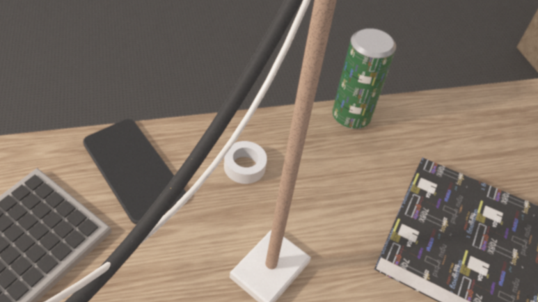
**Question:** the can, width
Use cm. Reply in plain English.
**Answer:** The width across the can works out to 5 cm.

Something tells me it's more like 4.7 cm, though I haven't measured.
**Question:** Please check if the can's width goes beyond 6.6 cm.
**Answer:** no

